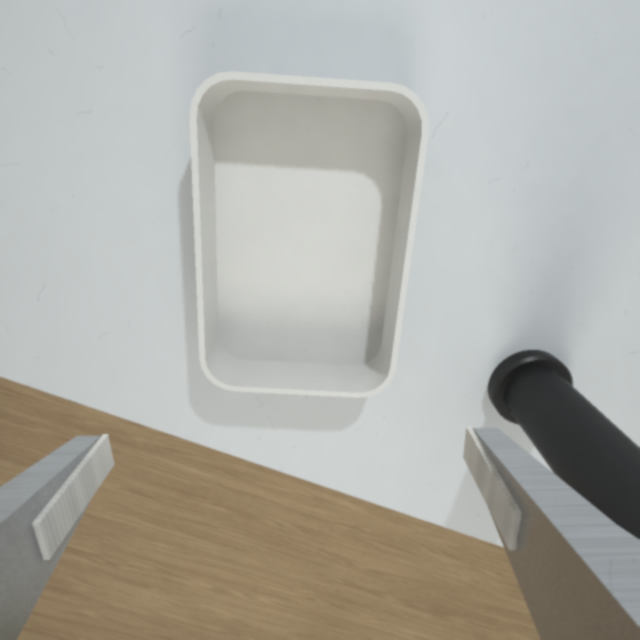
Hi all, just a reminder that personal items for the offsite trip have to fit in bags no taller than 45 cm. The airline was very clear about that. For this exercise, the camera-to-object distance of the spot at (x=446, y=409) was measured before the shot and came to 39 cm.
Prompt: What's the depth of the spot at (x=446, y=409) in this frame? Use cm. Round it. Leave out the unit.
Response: 39

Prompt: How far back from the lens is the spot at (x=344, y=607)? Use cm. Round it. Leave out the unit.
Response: 131

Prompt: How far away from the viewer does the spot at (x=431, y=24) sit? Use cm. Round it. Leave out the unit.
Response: 28

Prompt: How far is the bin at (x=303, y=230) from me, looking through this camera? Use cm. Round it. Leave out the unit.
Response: 33

